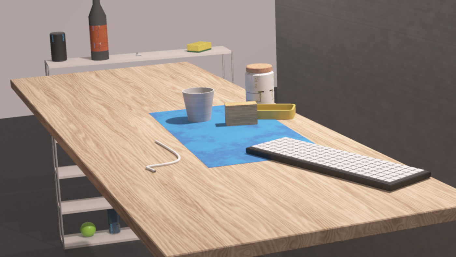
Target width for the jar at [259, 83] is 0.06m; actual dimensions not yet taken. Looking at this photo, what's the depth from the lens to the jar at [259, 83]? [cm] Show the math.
True span ≈ 7.8 cm
Edge pixels: (245, 84), (273, 83)
Span in the image = √((273 − 245)² + (84 − 83)²) = 28 px
Focal length ≈ 950 px
Depth = focal length × true span / span in the image = 950 × 7.8 / 28 = 264.6 cm
